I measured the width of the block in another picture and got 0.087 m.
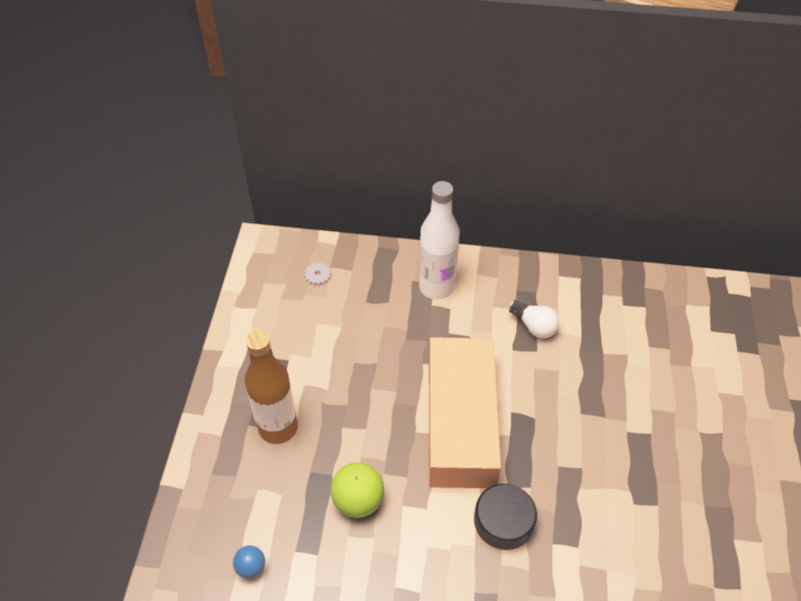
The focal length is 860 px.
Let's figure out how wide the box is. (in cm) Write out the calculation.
Depth ≈ 121.8 cm
Opposite edges: (429, 412), (497, 412)
Size in the image = 497 − 429 = 68 px
Physical size = depth × size in the image ÷ focal length = 121.8 × 68 ÷ 860 = 9.6 cm
